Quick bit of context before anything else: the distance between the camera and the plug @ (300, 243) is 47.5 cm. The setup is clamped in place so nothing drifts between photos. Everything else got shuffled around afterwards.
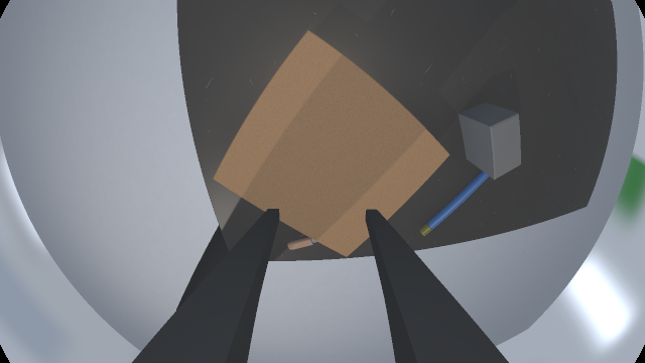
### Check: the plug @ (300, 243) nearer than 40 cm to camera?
no

